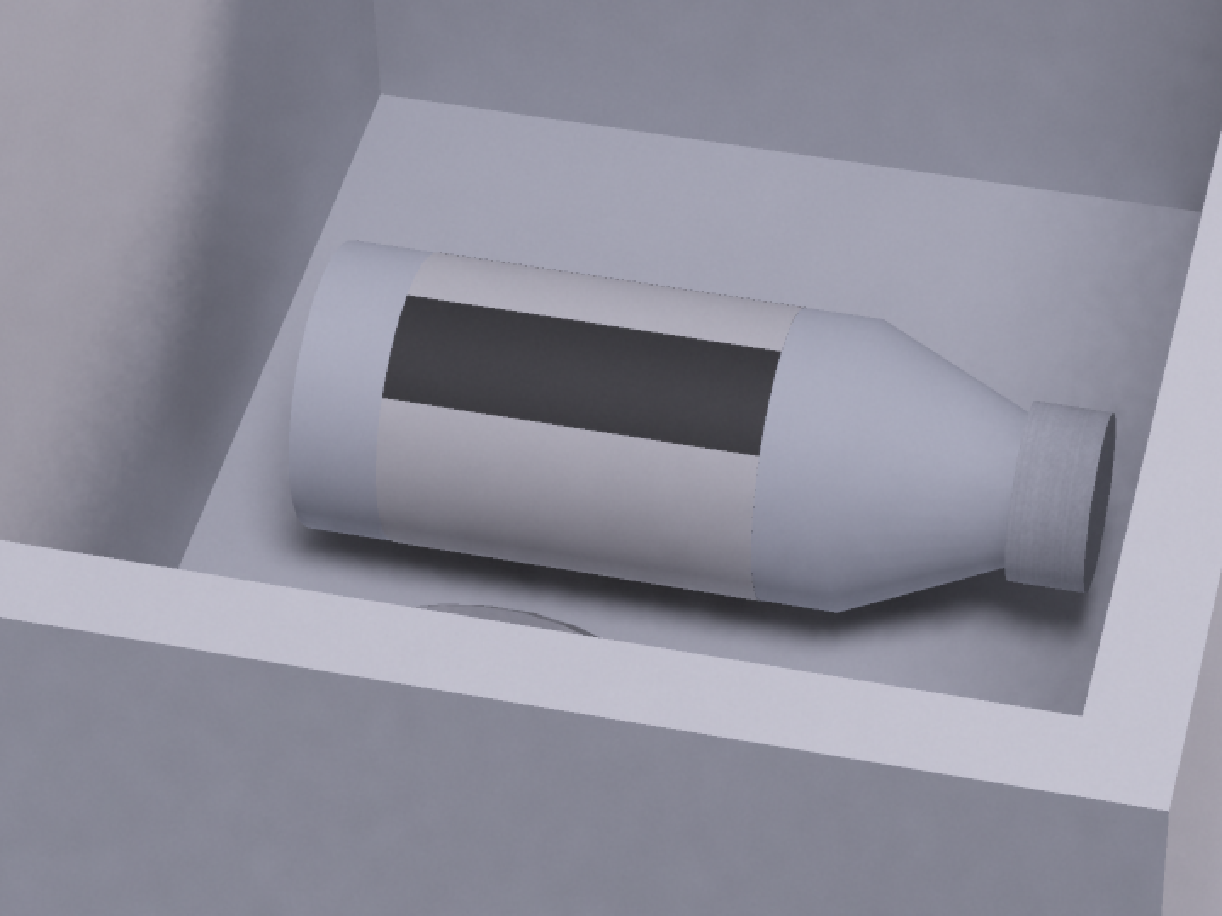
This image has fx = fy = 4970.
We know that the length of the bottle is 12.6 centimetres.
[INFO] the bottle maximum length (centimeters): 12.6
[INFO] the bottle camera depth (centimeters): 75.7
